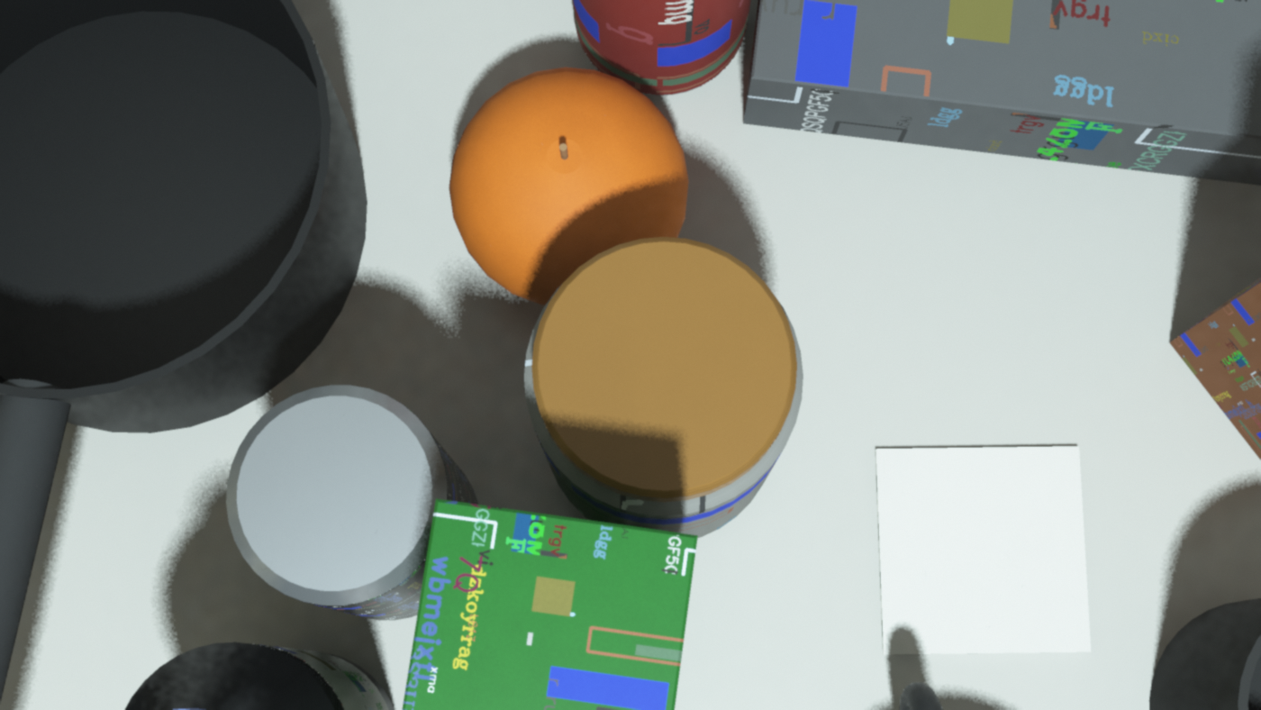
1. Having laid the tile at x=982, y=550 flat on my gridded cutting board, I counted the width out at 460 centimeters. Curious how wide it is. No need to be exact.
About 7 centimeters, going by the photo. Is 460 centimeters a typo?
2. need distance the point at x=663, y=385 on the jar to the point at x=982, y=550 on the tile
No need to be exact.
~18 centimeters.
